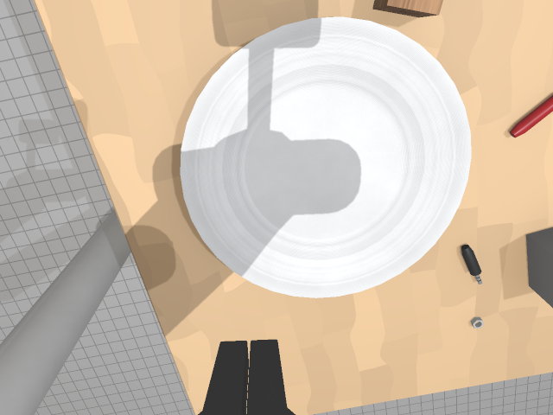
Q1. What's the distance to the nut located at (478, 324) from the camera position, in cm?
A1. 38.1 cm

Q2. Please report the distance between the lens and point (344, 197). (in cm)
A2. 32.2 cm

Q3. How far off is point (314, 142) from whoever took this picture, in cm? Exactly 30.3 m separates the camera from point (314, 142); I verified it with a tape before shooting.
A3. I think there's been a mix-up: it looks like 30.3 cm, not 30.3 m.

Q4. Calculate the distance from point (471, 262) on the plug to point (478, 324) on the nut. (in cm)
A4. 7.8 cm

